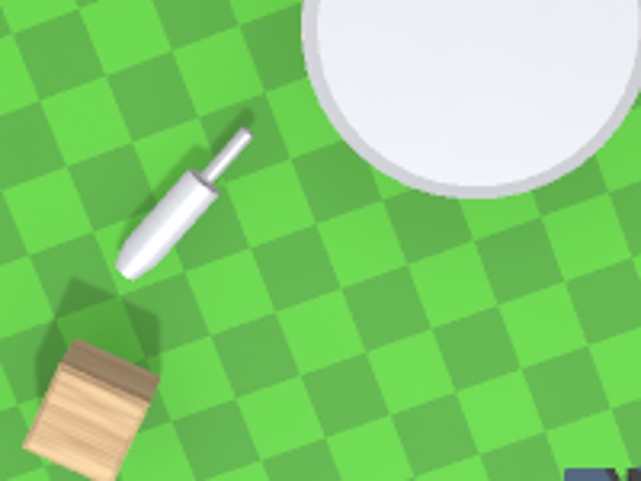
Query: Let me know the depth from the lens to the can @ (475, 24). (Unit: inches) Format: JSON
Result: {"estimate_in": 16.3}
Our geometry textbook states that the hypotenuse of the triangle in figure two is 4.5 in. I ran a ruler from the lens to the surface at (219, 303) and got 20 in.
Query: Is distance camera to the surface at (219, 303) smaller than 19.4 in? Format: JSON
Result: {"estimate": false}
